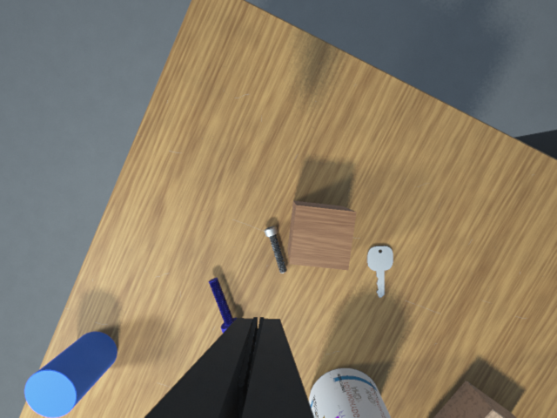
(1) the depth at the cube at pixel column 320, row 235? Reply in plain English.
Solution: The camera is 22.1 centimetres from the cube at pixel column 320, row 235.
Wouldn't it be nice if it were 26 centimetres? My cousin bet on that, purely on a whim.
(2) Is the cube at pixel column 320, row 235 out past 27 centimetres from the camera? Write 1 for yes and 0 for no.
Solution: 0
